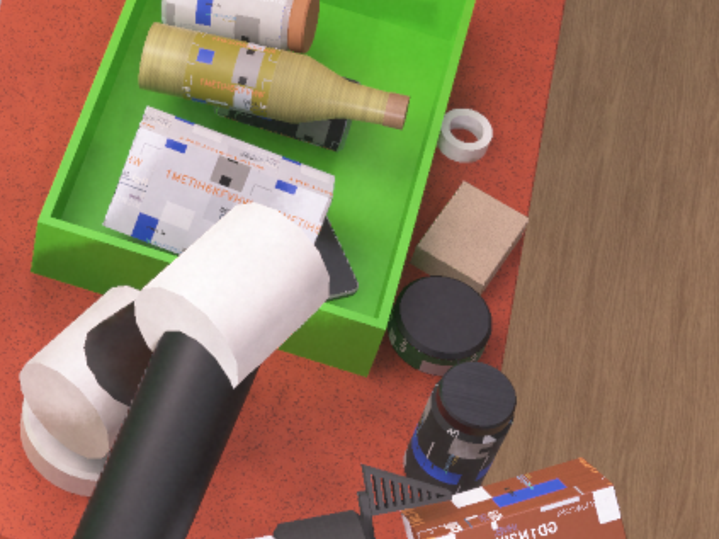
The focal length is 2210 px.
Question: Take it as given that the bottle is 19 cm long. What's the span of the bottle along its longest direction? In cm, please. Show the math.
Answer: Actual span = 19.0 cm (your figure)
There's nothing to calculate: the length is 19.0 cm.
